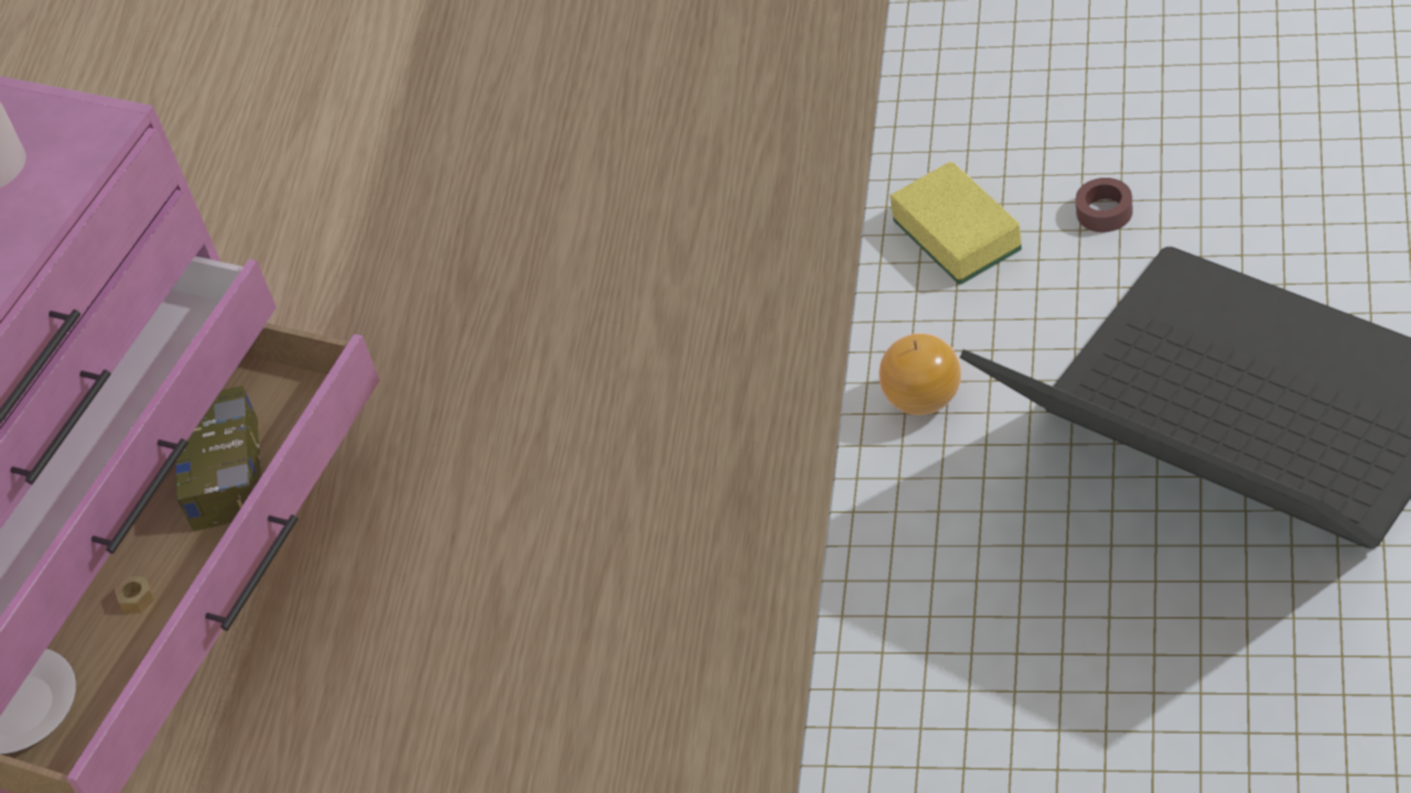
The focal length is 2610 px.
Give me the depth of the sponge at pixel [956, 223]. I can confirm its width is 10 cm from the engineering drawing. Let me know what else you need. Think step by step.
Actual span = 10.0 cm (as stated)
Endpoints: (926, 252), (985, 192)
Span in the image = sqrt((985 - 926)^2 + (252 - 192)^2) = 84 px
Distance = focal length * actual span / span in the image = 2610 * 10.0 / 84 = 310.7 cm
